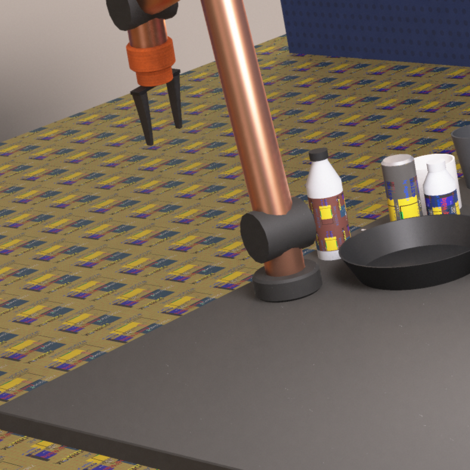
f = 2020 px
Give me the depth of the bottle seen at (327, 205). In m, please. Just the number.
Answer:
3.16
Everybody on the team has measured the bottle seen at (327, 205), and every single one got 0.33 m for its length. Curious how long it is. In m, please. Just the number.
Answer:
0.33
